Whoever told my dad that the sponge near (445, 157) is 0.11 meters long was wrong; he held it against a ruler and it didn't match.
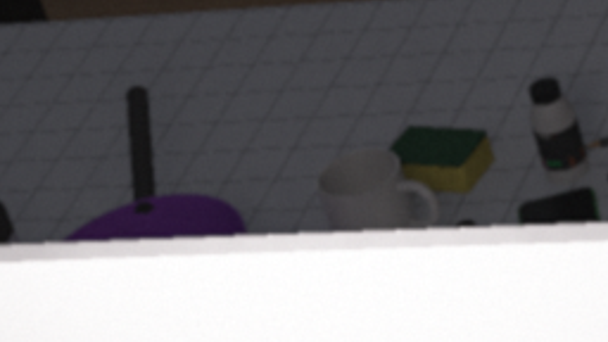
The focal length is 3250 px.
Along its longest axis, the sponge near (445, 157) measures 0.09 meters.
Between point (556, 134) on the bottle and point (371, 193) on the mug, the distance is 0.19 meters.
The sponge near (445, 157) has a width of 0.06 meters.
